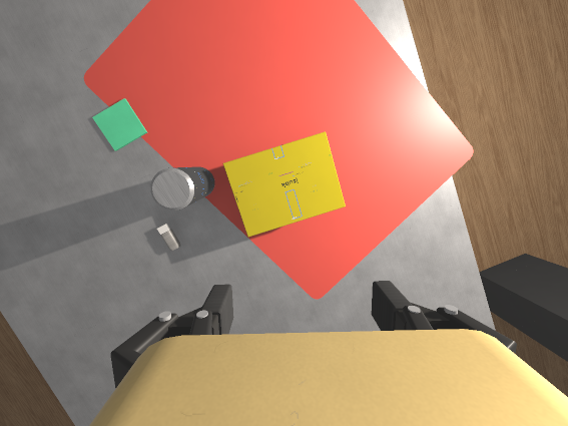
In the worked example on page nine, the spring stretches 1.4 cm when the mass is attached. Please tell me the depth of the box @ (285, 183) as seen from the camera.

37.4 cm.

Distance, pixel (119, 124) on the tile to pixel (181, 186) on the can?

21 cm.

